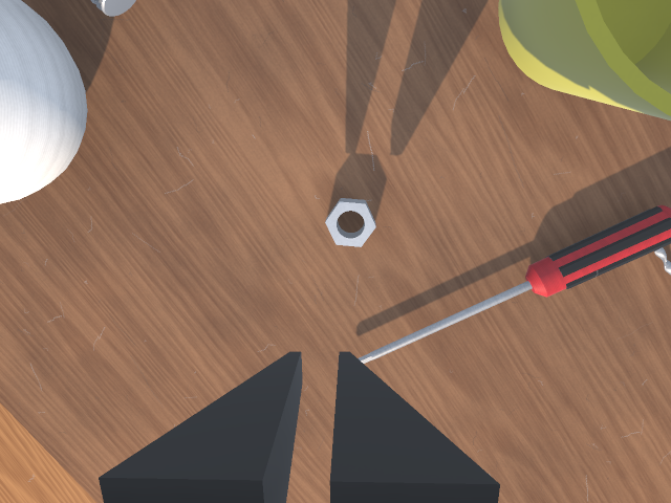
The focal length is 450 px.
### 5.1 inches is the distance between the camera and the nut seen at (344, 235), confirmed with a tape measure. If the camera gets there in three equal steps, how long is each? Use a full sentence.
Going by the figure you gave, it's 1.7 inches.

